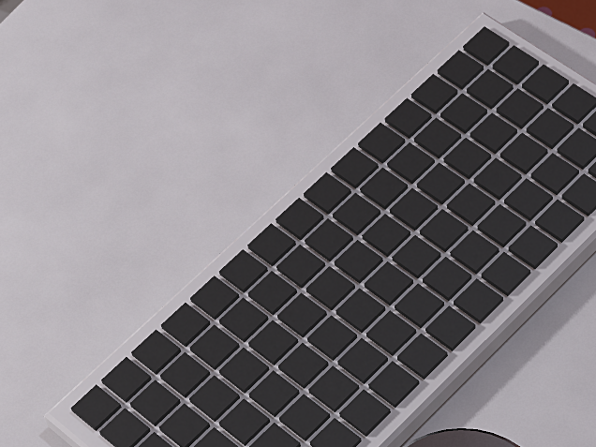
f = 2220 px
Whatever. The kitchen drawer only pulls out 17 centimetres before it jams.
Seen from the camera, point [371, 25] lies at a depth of 112.7 centimetres.
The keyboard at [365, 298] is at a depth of 101.4 centimetres.
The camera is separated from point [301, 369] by 99.6 centimetres.
